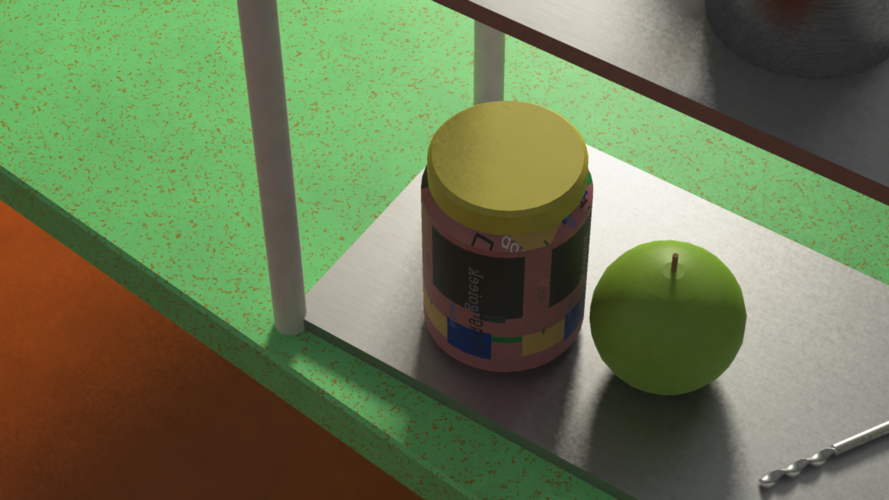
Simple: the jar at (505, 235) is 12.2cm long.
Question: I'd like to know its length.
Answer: 12.2cm

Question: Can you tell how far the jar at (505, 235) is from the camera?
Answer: 79.5cm

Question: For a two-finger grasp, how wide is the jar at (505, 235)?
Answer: 7.2cm

